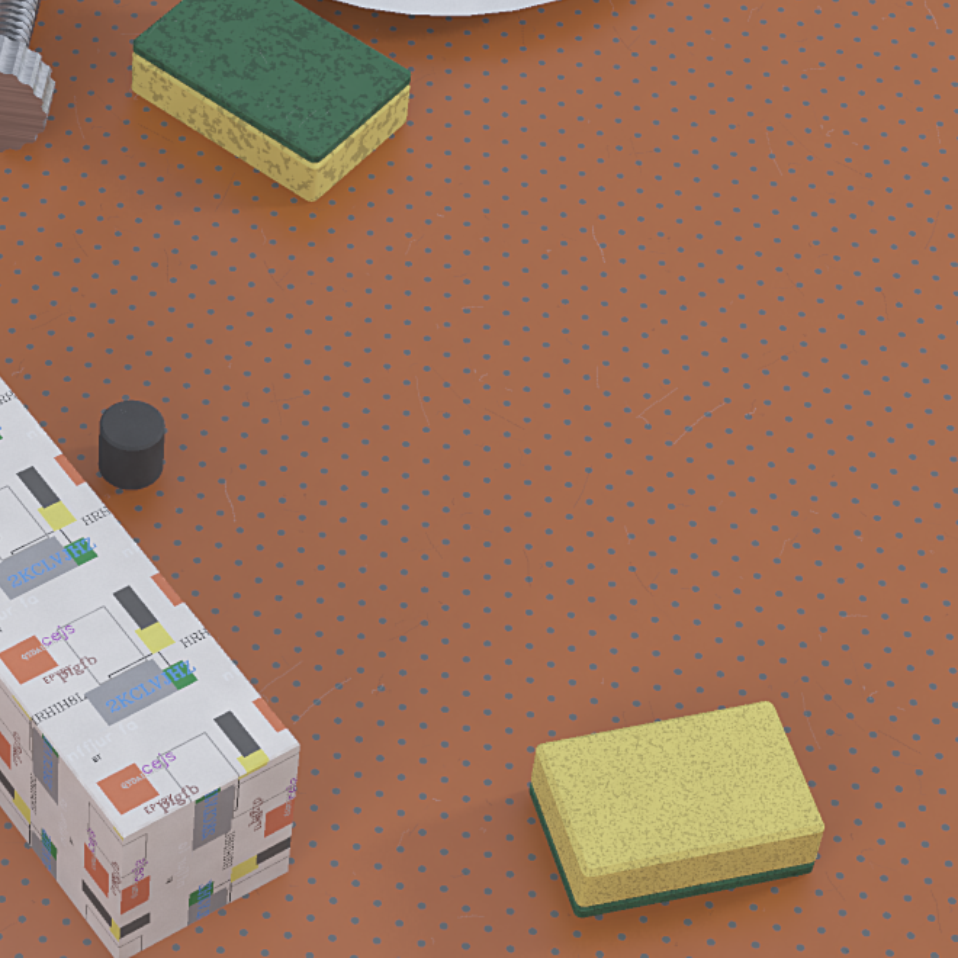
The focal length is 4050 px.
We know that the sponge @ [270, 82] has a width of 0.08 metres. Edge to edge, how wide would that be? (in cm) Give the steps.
Actual span ~ 8.0 cm (given)
So the width is 8.0 cm.
